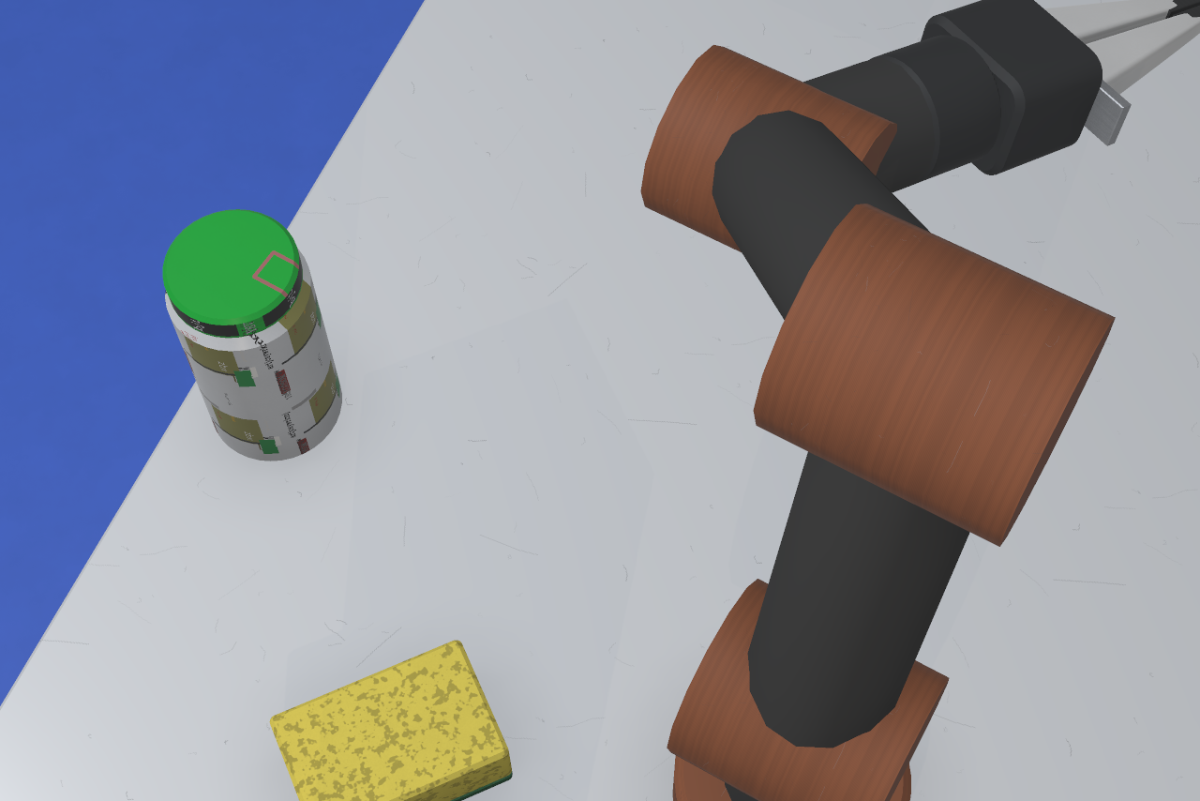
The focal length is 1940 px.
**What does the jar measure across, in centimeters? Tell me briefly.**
About 6 cm across.

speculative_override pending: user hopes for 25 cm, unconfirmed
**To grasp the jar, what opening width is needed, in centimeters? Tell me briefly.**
Probably around 6 cm.

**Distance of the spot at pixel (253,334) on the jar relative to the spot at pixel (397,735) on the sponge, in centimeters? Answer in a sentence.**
I'd say 19 cm.

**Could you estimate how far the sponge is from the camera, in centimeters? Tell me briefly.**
Depth: 85 cm.

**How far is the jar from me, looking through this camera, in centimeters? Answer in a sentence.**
It's 86 cm away.

